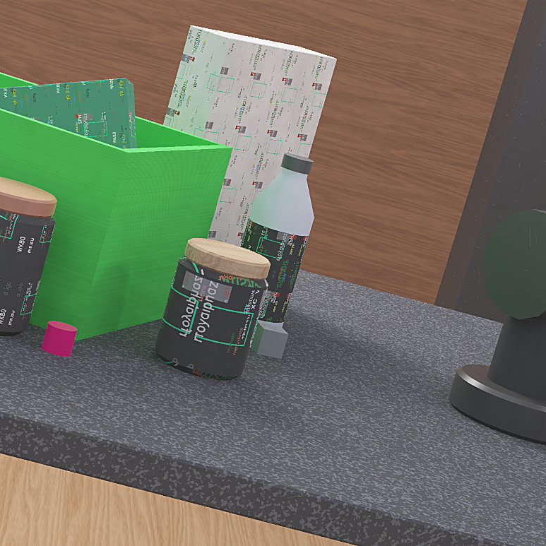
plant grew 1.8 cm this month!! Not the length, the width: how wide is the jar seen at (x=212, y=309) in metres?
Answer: About 0.08 m.
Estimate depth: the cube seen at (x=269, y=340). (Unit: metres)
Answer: About 1.77 m.
